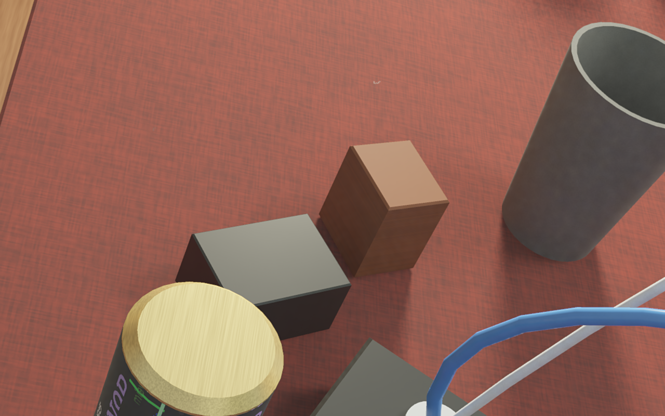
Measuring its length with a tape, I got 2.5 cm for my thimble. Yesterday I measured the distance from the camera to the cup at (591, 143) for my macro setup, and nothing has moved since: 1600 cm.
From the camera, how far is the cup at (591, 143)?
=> I think there's been a mix-up: it looks like 61.3 cm, not 1600 cm.
